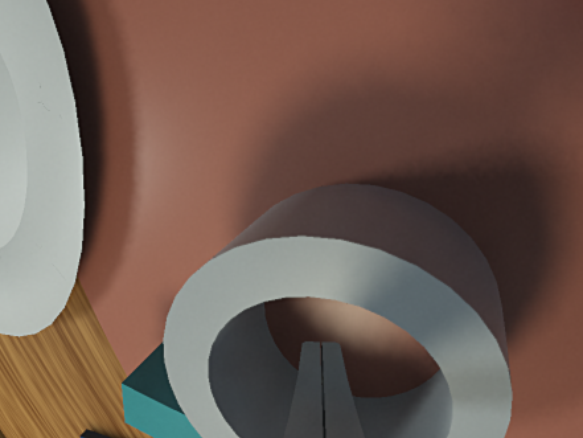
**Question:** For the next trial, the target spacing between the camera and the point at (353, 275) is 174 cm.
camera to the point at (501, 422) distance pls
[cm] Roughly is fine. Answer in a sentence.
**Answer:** The point at (501, 422) has a depth from the camera of 11 cm.

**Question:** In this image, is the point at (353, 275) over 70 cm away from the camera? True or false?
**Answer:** False

